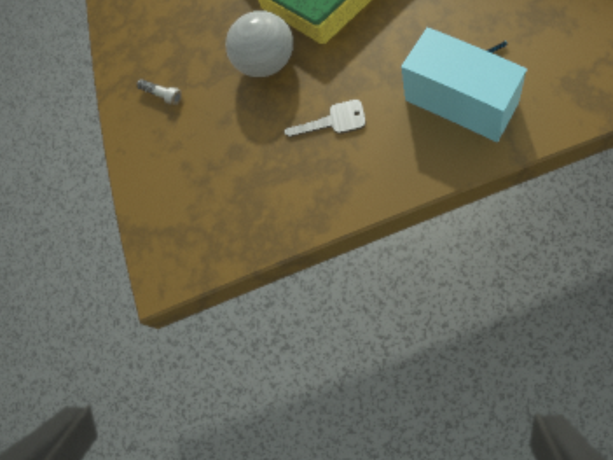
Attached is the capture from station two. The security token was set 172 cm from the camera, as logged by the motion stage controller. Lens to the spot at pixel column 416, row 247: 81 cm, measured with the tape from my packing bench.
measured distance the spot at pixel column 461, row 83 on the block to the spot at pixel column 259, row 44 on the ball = 10 cm.
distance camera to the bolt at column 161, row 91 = 28 cm.
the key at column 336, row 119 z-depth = 26 cm.
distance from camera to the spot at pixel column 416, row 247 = 81 cm.
